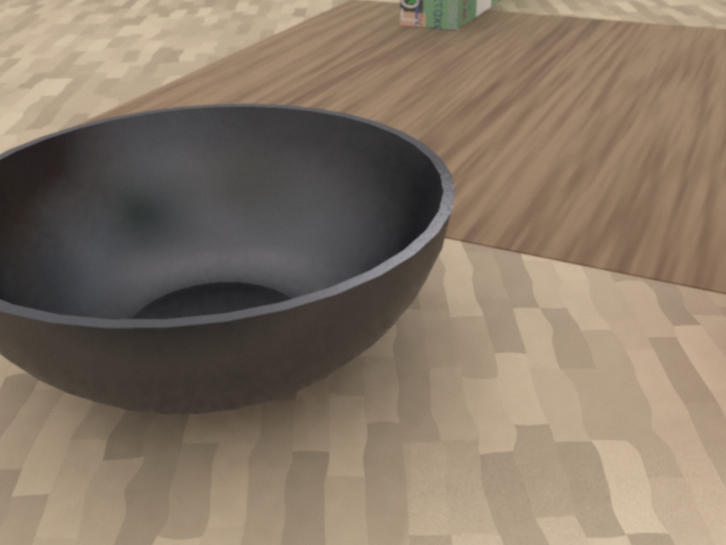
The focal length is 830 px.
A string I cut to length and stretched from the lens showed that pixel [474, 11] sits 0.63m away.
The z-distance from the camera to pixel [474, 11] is 0.63m.
